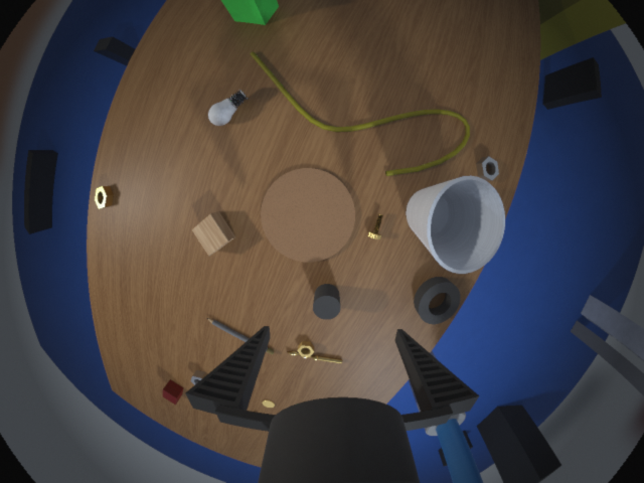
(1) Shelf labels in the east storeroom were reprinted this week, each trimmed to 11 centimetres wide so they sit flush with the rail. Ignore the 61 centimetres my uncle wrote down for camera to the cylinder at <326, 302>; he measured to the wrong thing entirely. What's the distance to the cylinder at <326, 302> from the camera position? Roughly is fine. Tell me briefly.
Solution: The depth of the cylinder at <326, 302> is 24 centimetres.
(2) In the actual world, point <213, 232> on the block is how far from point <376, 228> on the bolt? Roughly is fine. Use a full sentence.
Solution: Measured point to point, point <213, 232> on the block and point <376, 228> on the bolt are 18 centimetres apart.
